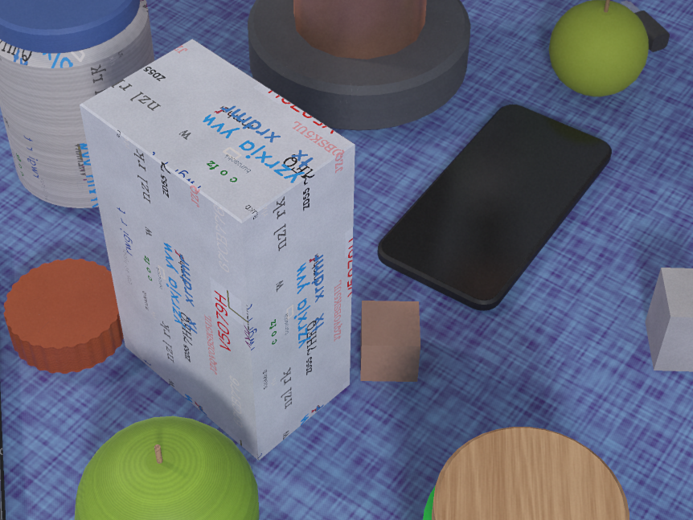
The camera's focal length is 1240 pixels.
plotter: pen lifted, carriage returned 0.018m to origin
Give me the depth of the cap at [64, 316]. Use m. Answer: 0.628m
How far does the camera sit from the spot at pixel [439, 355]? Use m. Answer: 0.64m
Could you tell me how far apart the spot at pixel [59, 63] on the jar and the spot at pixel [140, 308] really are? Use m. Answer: 0.135m
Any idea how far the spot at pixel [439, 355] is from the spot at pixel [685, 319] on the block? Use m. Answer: 0.124m
